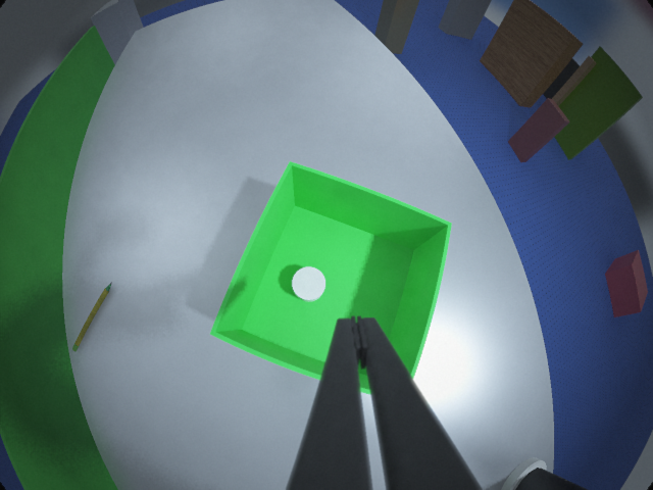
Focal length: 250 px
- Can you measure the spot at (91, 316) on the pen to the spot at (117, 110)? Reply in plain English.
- They're about 37.8cm apart.
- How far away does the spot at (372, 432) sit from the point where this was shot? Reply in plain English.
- Close to 20.7cm.
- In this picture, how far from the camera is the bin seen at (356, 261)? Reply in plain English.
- 25.8cm, roughly.
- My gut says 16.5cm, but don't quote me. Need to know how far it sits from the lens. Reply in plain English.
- 25.8cm or so.
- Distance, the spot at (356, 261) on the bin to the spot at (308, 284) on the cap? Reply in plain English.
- Estimated: 6.1cm.
